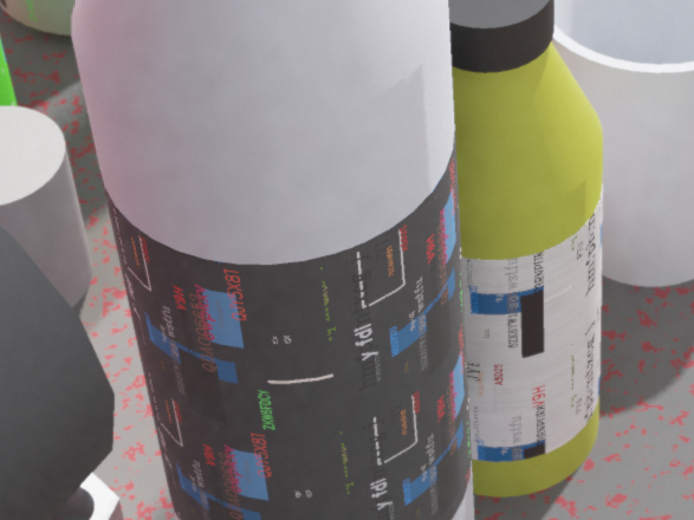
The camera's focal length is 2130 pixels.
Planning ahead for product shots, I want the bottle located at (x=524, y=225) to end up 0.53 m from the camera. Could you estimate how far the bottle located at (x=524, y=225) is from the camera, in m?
0.499 m

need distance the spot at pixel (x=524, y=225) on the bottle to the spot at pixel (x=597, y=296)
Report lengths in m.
0.05 m

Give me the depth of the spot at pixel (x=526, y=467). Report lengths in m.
0.563 m

